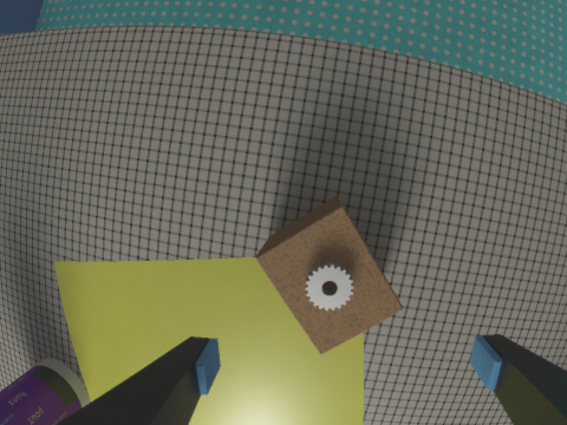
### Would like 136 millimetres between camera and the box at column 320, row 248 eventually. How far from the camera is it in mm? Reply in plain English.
The camera is 182 millimetres from the box at column 320, row 248.

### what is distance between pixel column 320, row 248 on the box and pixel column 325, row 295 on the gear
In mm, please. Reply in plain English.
Roughly 24 millimetres.

